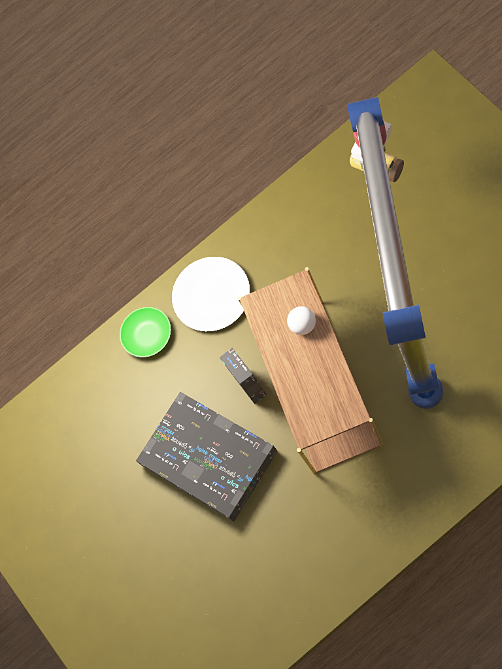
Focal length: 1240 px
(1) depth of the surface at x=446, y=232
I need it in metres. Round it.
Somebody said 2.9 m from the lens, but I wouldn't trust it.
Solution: approximately 3.2 m
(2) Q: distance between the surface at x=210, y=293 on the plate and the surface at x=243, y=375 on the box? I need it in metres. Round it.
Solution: approximately 0.4 m
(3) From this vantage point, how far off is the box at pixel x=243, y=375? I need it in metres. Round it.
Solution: approximately 3 m
